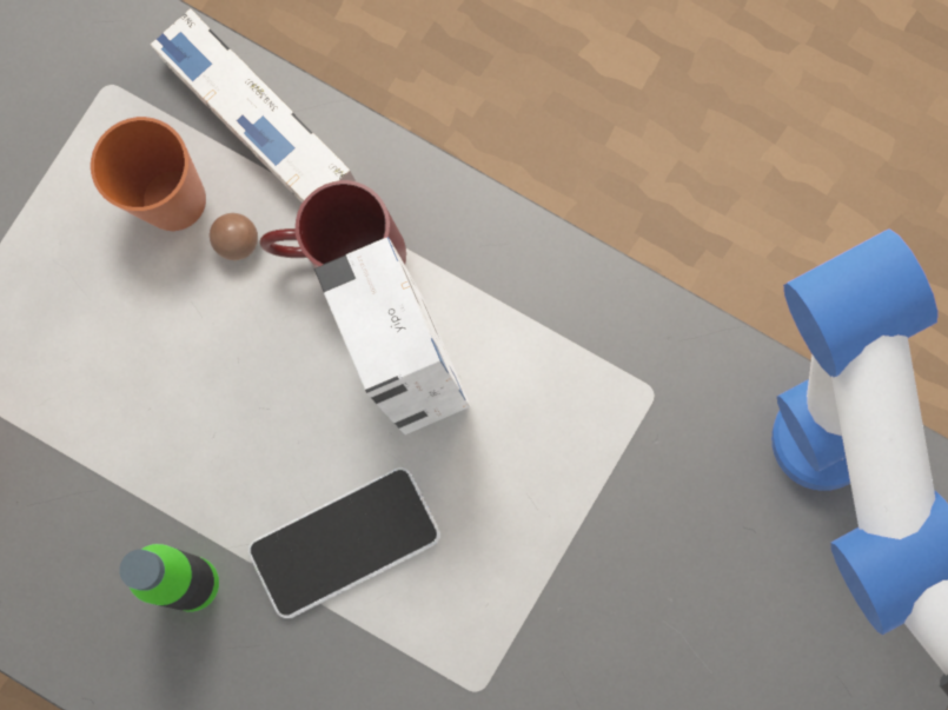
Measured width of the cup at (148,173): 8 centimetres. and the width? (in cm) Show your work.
Physical size = 8.0 cm, as given
Answer: 8.0 cm
